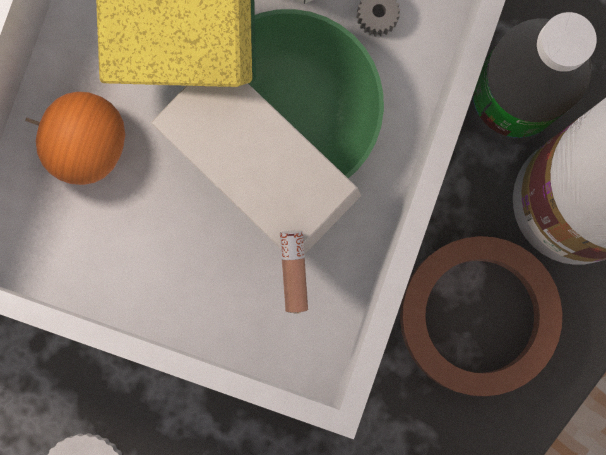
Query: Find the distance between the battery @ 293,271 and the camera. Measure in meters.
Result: about 1.049 meters
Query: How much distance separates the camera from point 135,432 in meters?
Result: about 1.14 meters
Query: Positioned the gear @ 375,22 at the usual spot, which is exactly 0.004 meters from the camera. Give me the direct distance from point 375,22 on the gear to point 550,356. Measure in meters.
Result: about 0.251 meters
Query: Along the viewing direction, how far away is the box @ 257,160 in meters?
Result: about 1.071 meters
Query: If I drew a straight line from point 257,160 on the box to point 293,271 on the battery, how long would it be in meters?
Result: about 0.076 meters
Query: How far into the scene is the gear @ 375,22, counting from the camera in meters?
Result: About 1.141 meters, going by the photo. Is 0.004 meters a typo?
